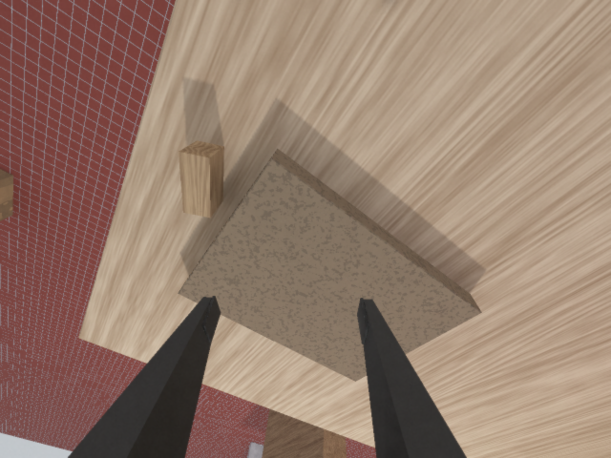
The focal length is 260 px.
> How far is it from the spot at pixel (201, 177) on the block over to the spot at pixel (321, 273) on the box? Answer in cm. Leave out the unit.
11.4
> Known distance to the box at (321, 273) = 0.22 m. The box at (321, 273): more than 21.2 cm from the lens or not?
Yes
